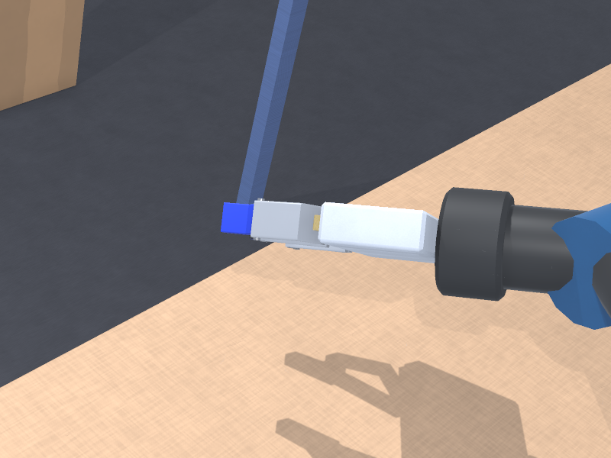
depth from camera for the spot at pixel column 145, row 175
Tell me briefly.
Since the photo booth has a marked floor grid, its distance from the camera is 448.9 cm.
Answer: The spot at pixel column 145, row 175 is at a depth of 448.9 cm.
